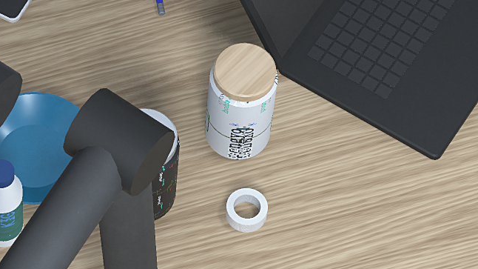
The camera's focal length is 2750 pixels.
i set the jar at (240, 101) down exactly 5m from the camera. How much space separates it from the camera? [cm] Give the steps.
Depth: about 500.0 cm (given)
Answer: 500.0 cm
